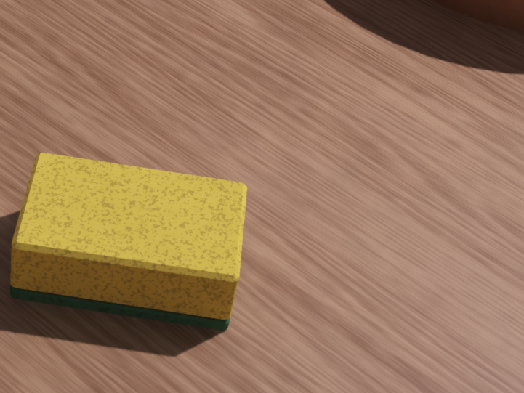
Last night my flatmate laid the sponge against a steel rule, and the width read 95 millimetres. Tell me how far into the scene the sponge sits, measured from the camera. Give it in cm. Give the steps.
Actual size ~ 9.5 cm (from the question)
Edges: (17, 223), (240, 257)
Size in the image = sqrt((240 - 17)**2 + (257 - 223)**2) = 226 px
Focal length ~ 1250 px
Depth = focal length * actual size / size in the image = 1250 * 9.5 / 226 = 52.5 cm
